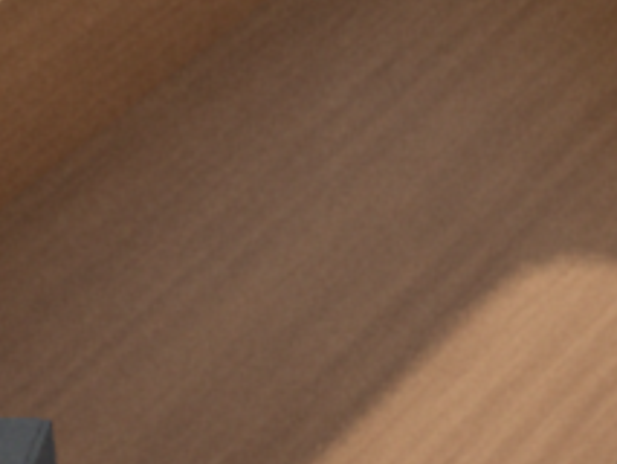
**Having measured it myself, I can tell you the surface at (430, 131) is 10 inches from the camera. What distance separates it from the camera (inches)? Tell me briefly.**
Seen from the camera, the surface at (430, 131) lies at a depth of 10 inches.

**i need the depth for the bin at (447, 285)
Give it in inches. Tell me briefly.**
The z-distance from the camera to the bin at (447, 285) is 9.7 inches.

